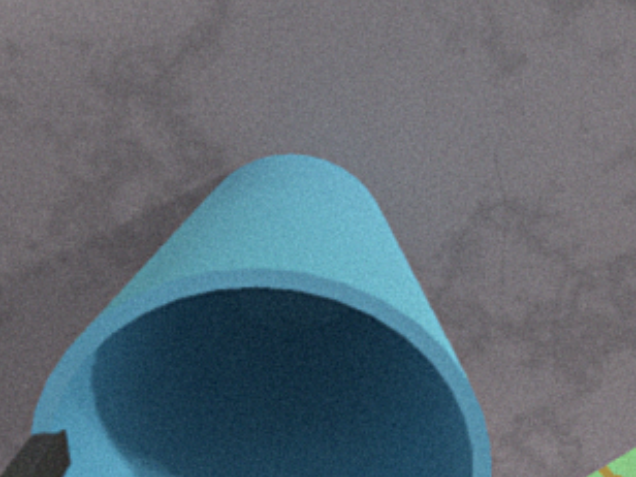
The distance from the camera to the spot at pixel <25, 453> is 12.1 centimetres.
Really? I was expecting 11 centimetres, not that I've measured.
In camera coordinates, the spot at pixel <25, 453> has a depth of 12.1 centimetres.
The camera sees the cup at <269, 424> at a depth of 21 centimetres.
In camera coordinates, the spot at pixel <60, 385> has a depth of 13.8 centimetres.
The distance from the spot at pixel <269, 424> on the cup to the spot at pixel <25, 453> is 9.5 centimetres.
